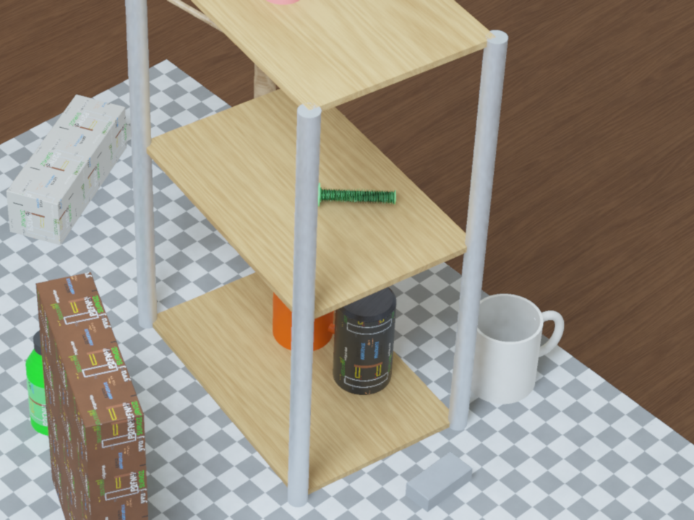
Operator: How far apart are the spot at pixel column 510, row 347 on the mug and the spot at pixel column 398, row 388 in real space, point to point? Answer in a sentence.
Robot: Measured in 3D, the distance from the spot at pixel column 510, row 347 on the mug to the spot at pixel column 398, row 388 is 14 cm.
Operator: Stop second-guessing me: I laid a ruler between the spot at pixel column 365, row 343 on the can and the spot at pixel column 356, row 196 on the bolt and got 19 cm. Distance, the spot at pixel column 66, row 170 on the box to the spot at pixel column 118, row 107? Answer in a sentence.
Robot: Taking depth into account, the spot at pixel column 66, row 170 on the box and the spot at pixel column 118, row 107 are 13 cm apart.
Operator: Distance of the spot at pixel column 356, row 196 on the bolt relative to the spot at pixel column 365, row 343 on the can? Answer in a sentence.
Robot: The Euclidean distance from the spot at pixel column 365, row 343 on the can to the spot at pixel column 356, row 196 on the bolt measures 19 cm.
